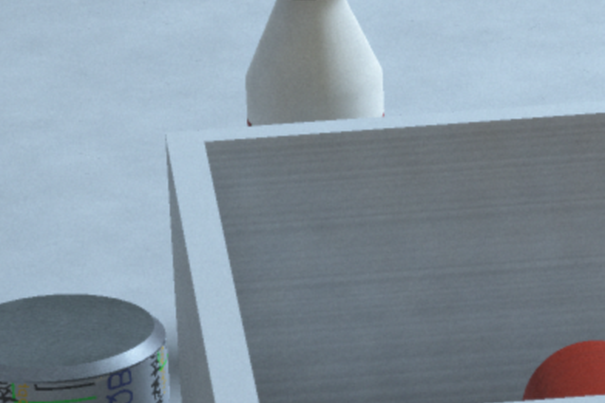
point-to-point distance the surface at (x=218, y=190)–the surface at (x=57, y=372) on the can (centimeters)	9
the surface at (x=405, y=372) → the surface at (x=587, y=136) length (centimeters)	11
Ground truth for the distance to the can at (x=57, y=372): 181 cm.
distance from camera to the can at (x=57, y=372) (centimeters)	181
